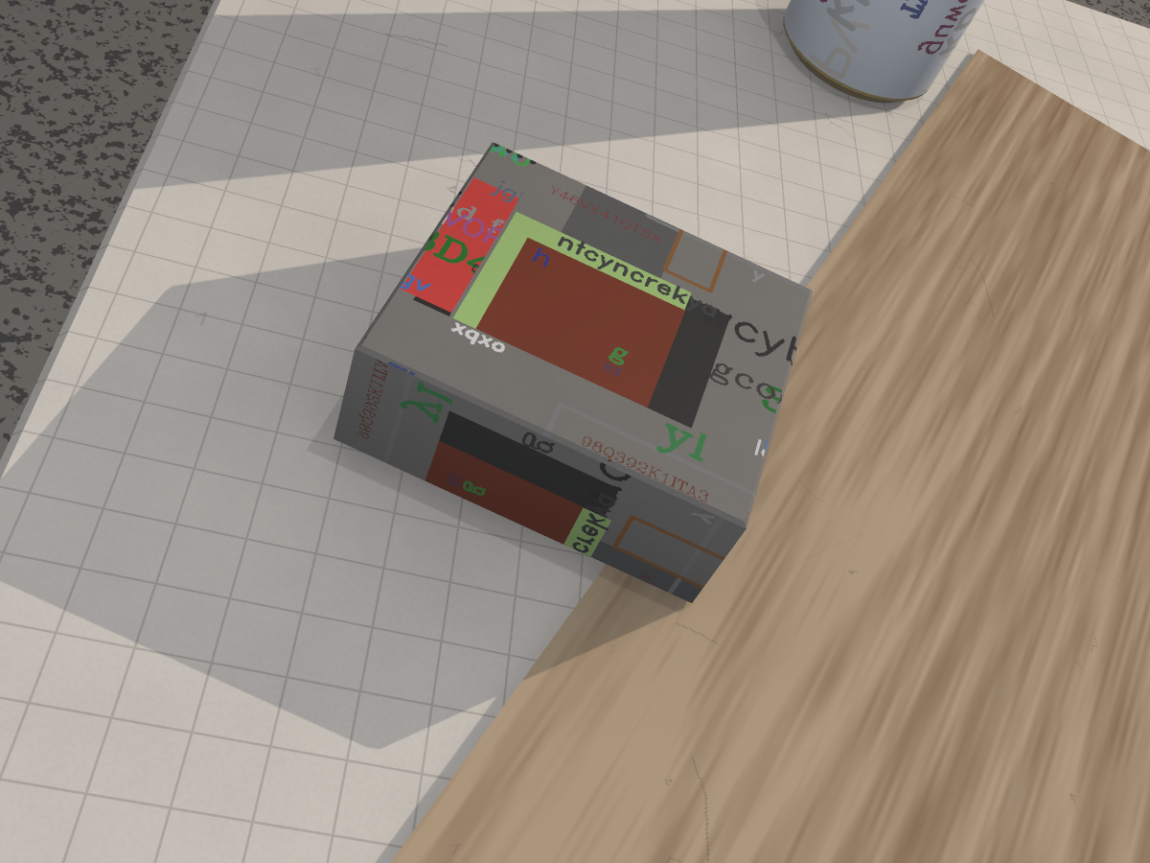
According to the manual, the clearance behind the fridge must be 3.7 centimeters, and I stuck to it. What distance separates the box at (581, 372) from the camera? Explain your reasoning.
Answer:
True size ≈ 7.7 cm
Edge pixels: (399, 284), (766, 452)
Size in pixels = √((766 − 399)² + (452 − 284)²) = 404 px
Focal length ≈ 1210 px
Distance = focal length × true size ÷ size in pixels = 1210 × 7.7 ÷ 404 = 23.1 cm
